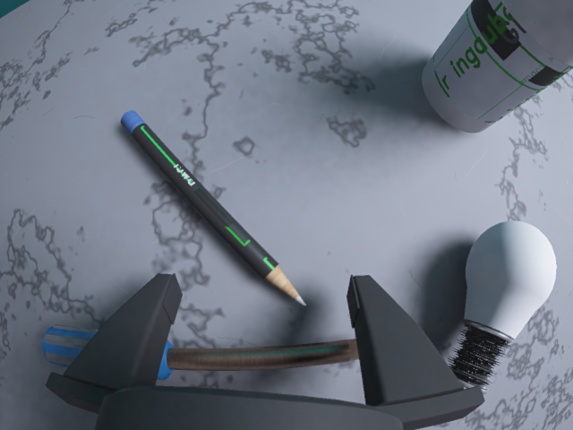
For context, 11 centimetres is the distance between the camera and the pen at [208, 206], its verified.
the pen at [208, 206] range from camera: 11 centimetres
